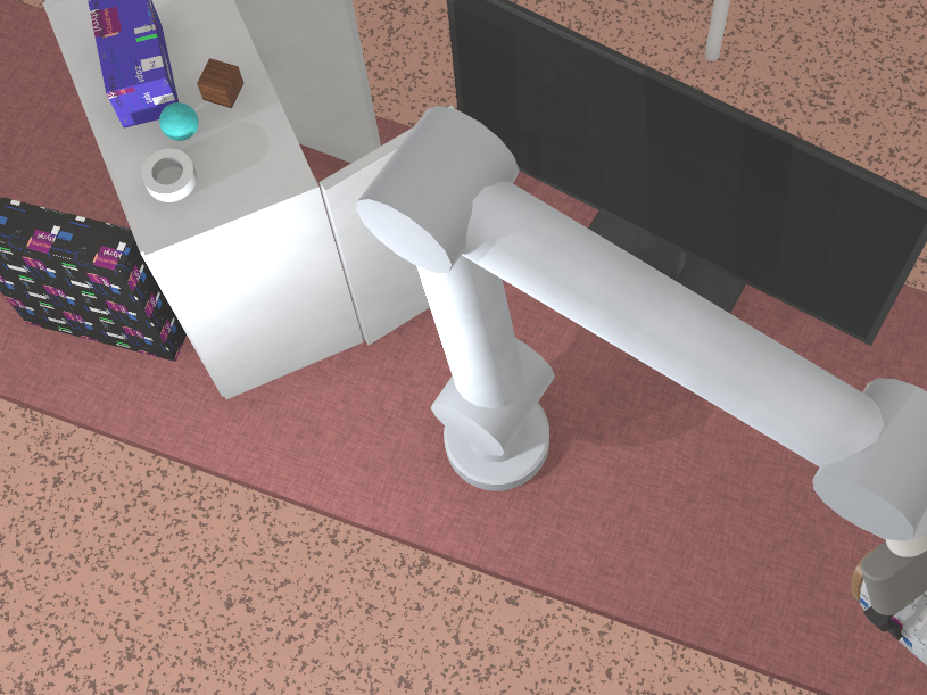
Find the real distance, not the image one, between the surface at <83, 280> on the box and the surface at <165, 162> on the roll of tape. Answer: 0.26 meters
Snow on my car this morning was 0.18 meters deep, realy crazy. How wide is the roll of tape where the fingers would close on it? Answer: 0.05 meters
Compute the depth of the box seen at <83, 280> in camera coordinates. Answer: 1.74 meters
